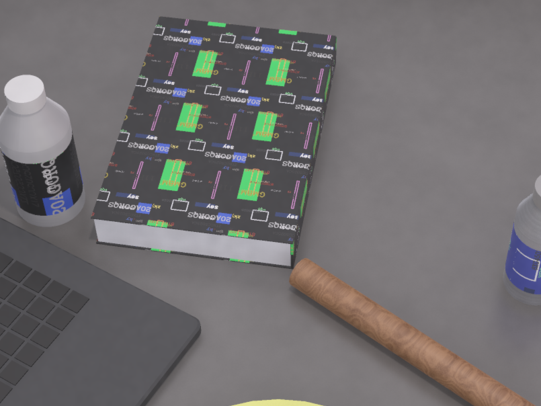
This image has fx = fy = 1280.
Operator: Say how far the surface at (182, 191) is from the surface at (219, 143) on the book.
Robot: About 6 cm
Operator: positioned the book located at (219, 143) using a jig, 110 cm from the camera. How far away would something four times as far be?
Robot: 440 cm
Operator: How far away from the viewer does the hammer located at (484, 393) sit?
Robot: About 95 cm
